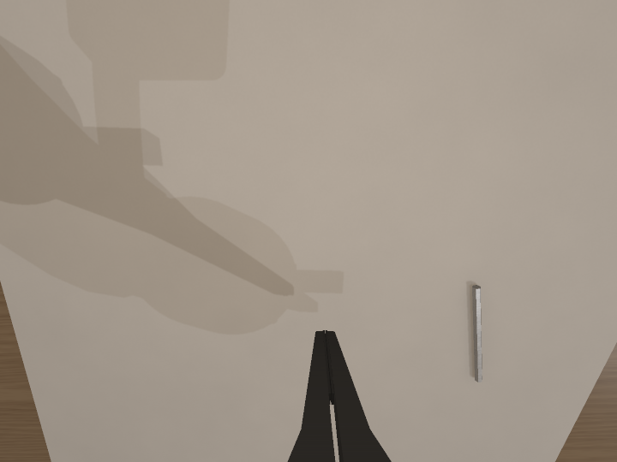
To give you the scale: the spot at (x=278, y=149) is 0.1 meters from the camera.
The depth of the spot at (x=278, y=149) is 0.1 meters.
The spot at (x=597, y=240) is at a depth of 0.11 meters.
